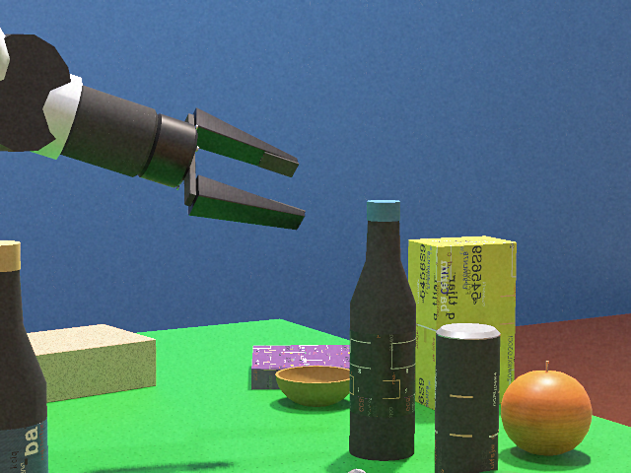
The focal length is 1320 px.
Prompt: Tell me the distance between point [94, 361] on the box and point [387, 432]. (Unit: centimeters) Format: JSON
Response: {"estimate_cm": 39.6}

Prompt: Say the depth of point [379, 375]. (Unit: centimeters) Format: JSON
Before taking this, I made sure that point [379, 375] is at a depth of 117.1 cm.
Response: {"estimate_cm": 117.1}

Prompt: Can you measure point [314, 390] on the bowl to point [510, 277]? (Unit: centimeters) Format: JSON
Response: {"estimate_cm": 23.8}

